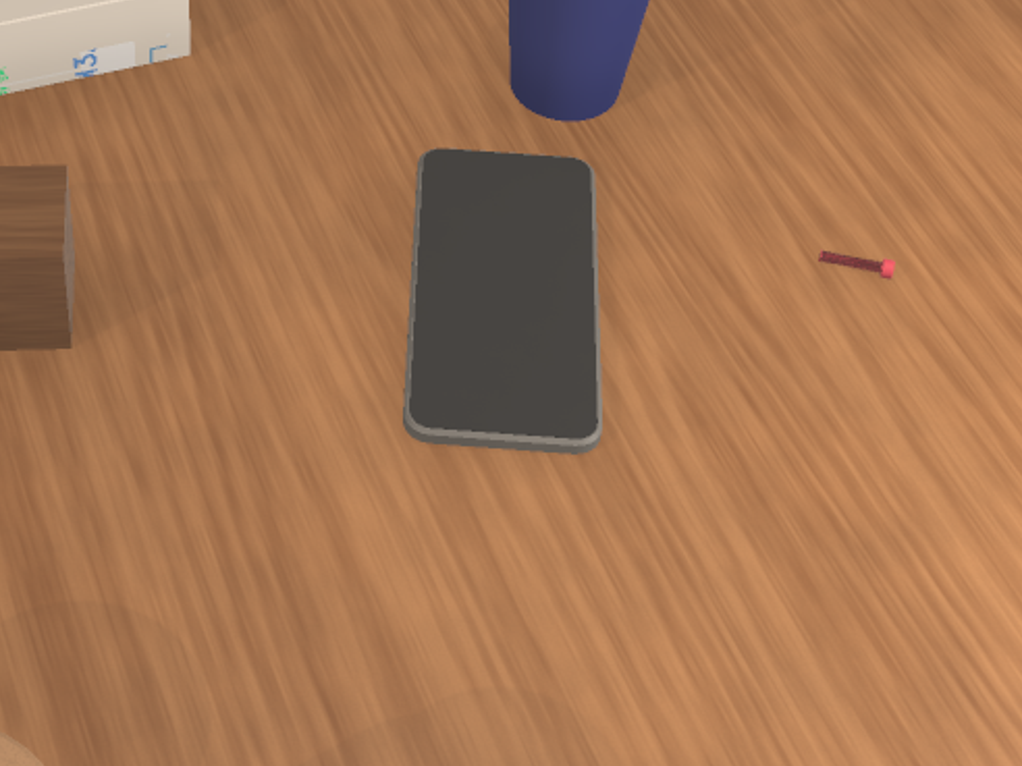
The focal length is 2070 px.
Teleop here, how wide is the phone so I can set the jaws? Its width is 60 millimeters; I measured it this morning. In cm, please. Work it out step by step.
Real span = 6.0 cm (as stated)
There's nothing to calculate: the width is 6.0 cm.
